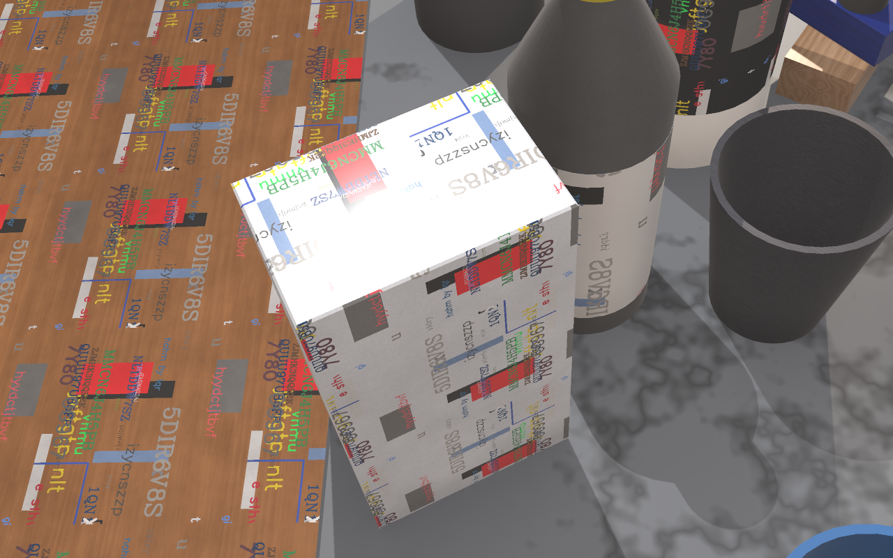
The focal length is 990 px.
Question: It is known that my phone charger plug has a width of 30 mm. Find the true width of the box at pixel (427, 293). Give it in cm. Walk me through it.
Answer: Distance from the camera ~ 29.8 cm
Edge pixels: (304, 356), (577, 240)
Span in the image = sqrt((577 - 304)**2 + (356 - 240)**2) = 297 px
Real span = distance from the camera * span in the image / focal length = 29.8 * 297 / 990 = 8.9 cm
